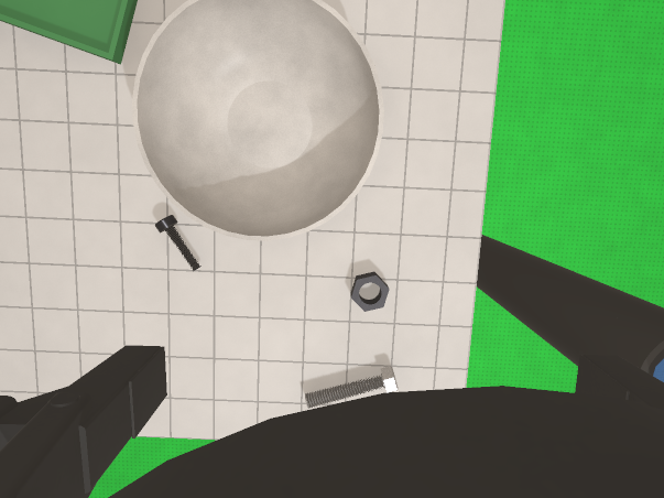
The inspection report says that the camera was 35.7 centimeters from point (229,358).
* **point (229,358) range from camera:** 35.7 centimeters
